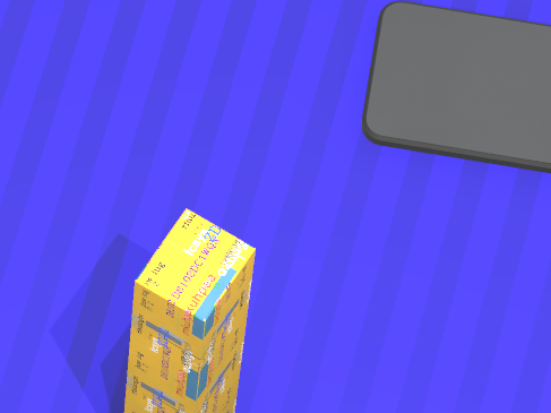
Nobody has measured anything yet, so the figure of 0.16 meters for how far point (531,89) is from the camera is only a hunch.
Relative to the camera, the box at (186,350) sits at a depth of 2.23 meters.
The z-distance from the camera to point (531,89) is 2.46 meters.
